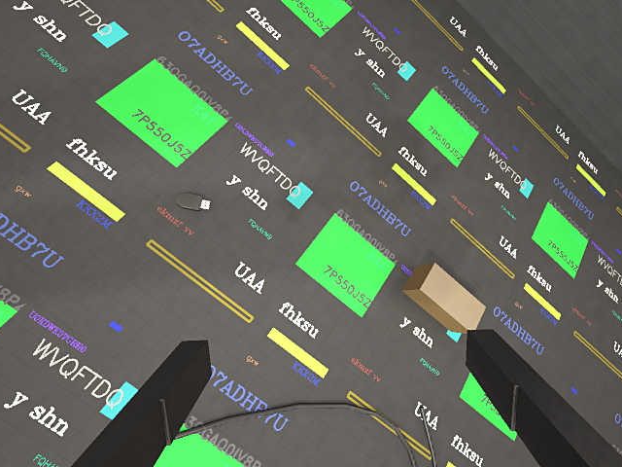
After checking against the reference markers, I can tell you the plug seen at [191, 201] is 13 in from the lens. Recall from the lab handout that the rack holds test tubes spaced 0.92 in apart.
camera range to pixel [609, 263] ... 19 in
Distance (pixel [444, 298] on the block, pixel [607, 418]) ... 13 in
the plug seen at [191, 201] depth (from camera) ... 13 in
